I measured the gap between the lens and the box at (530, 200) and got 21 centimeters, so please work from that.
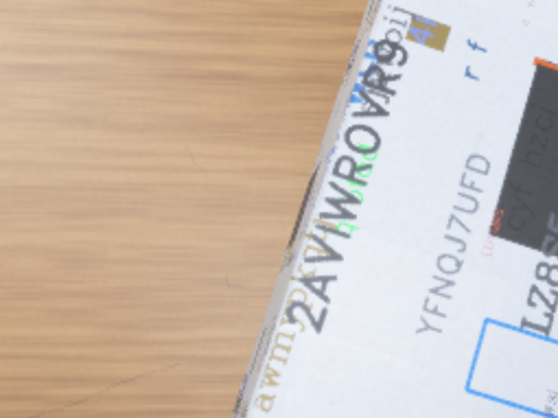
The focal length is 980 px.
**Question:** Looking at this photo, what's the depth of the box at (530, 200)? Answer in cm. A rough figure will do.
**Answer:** 21 centimeters from the camera.

